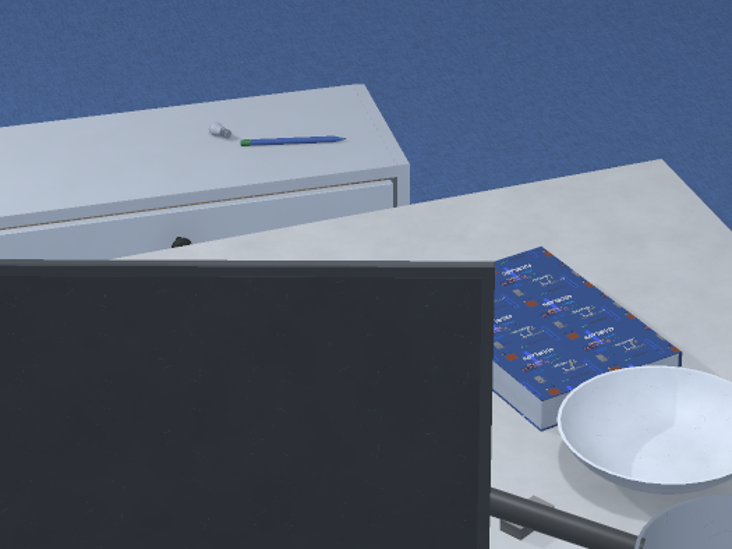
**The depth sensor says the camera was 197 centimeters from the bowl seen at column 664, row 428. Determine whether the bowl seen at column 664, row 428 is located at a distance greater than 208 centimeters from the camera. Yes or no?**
no

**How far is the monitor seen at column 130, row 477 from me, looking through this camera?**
about 160 centimeters

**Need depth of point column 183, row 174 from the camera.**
about 295 centimeters

